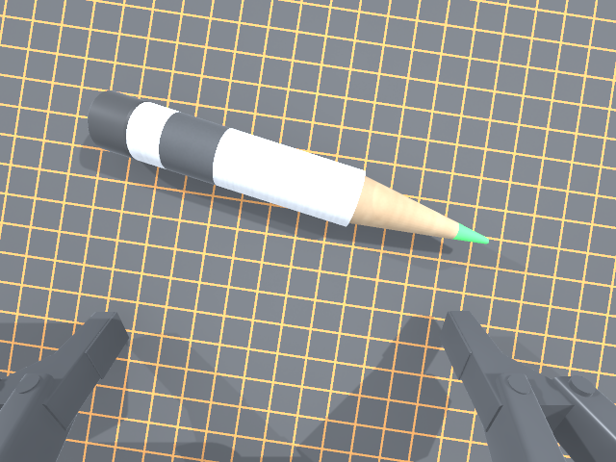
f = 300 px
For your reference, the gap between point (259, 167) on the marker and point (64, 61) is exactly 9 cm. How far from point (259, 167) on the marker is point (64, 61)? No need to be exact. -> 9 cm
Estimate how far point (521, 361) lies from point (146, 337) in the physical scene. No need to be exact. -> 14 cm
